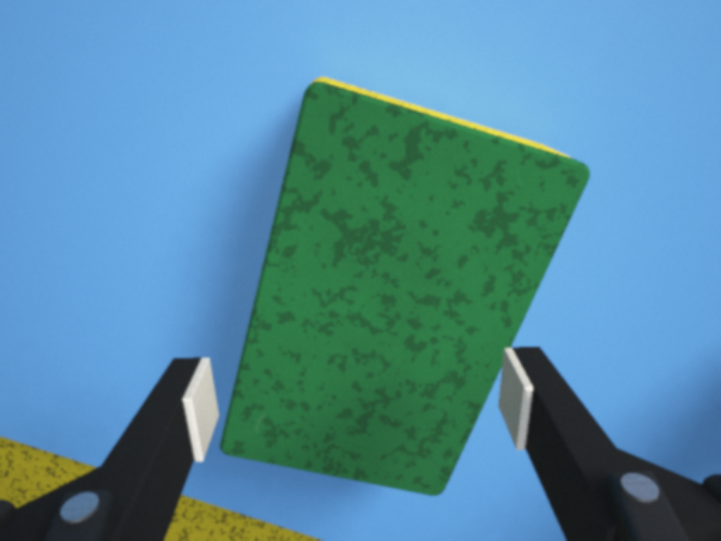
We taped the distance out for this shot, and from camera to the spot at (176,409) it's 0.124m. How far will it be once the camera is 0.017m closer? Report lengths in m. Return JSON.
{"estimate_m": 0.107}

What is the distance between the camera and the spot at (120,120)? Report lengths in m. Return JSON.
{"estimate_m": 0.198}

